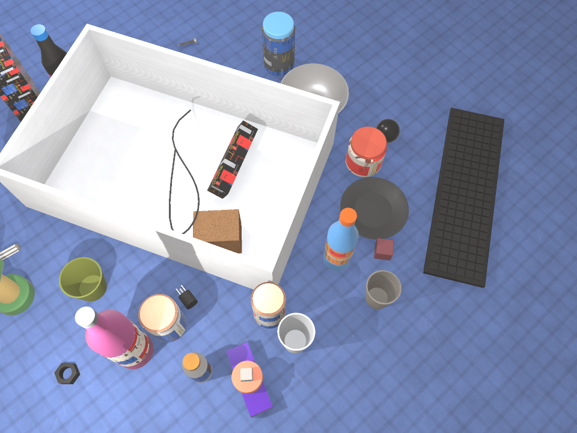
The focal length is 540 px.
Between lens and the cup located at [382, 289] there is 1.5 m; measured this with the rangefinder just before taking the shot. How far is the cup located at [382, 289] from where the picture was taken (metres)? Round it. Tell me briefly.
The camera is 1.5 m from the cup located at [382, 289].
